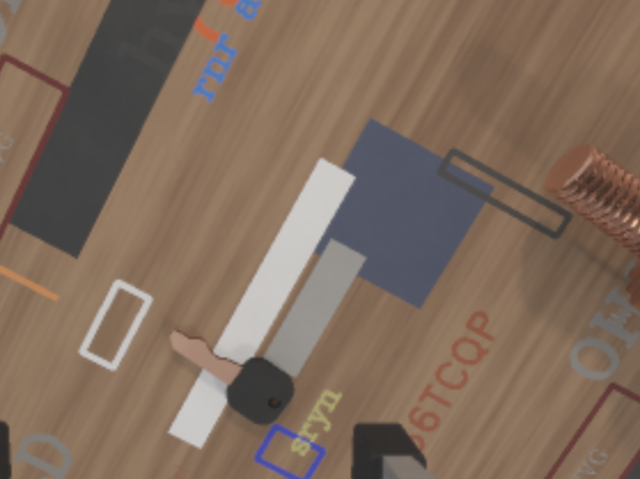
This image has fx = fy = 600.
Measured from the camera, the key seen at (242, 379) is 18.7 cm away.
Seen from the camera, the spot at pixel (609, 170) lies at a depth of 17.4 cm.
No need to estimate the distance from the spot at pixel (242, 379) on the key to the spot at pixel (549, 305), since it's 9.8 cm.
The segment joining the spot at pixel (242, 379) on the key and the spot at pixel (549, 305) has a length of 9.8 cm.
